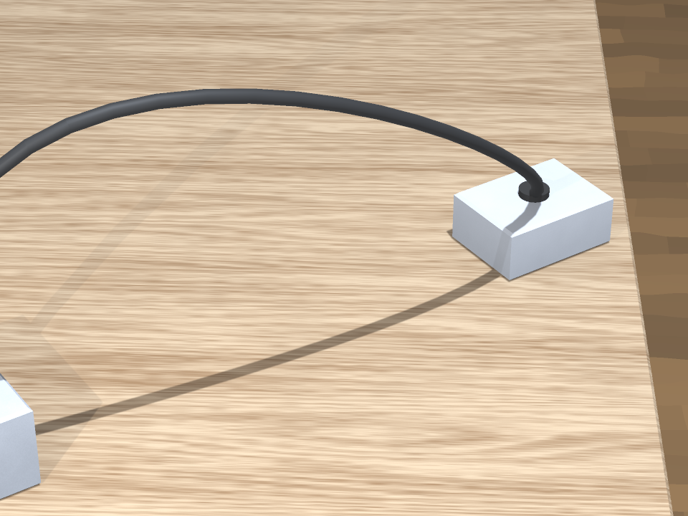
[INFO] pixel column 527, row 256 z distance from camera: 1.311 metres
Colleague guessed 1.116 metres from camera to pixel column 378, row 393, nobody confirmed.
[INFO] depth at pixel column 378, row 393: 1.211 metres
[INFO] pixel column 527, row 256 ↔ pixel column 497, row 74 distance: 0.284 metres
